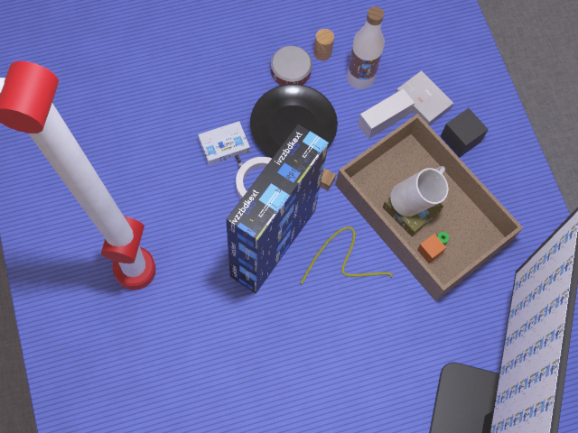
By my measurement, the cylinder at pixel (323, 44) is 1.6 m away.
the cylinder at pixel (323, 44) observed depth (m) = 1.6
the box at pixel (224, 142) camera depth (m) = 1.56
